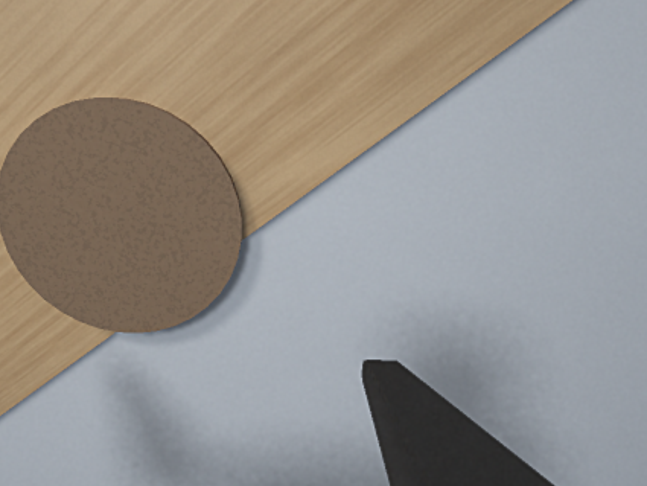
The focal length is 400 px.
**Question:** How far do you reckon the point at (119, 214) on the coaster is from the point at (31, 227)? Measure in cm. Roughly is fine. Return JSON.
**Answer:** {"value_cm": 3}

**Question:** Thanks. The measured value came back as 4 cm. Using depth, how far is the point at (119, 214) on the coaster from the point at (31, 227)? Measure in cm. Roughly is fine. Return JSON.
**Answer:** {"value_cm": 4}

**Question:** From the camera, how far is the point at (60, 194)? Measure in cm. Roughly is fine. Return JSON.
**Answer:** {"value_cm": 15}

